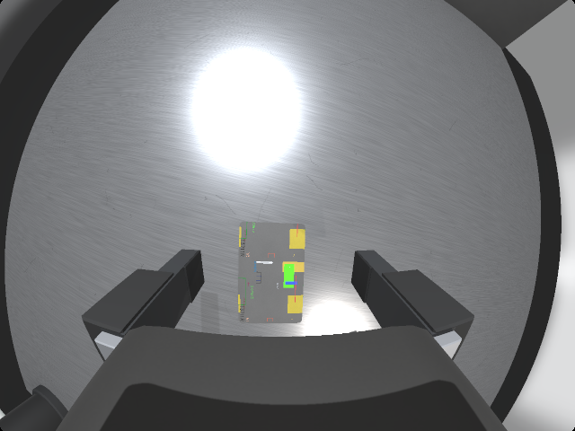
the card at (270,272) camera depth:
0.18 meters
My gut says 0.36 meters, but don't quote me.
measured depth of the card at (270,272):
0.18 meters
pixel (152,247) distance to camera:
0.17 meters
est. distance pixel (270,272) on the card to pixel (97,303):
0.13 meters
